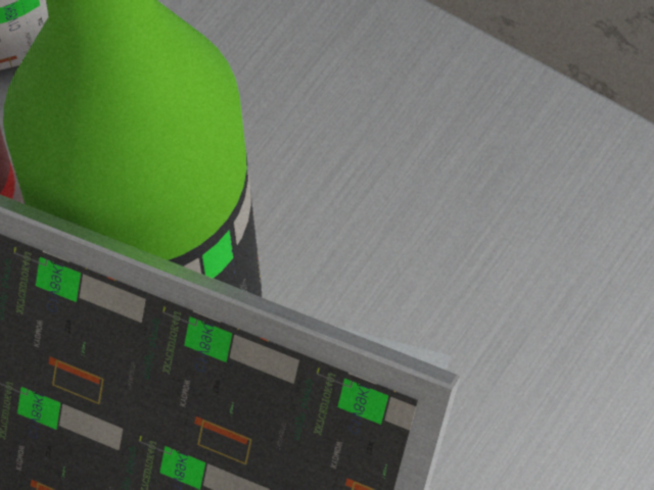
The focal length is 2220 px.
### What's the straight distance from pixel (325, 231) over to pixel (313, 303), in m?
approx. 0.033 meters

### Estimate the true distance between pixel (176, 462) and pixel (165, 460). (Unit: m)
approx. 0.004 meters

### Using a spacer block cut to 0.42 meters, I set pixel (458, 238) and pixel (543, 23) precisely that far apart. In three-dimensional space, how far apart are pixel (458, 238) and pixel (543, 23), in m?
0.42 meters

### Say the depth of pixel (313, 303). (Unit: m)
approx. 0.887 meters

